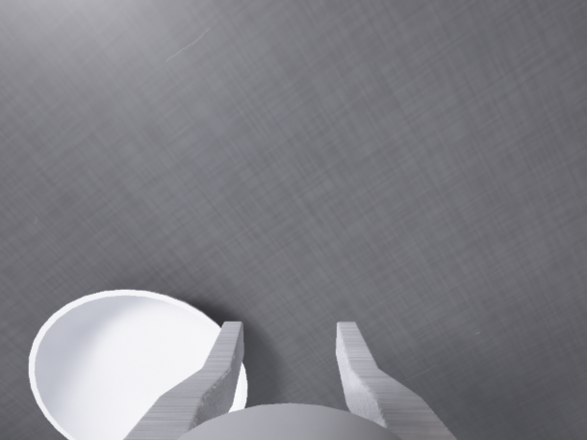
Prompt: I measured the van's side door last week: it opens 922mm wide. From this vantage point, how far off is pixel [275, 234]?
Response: Around 183mm.

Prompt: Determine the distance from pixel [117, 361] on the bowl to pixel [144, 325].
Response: Just about 32mm.

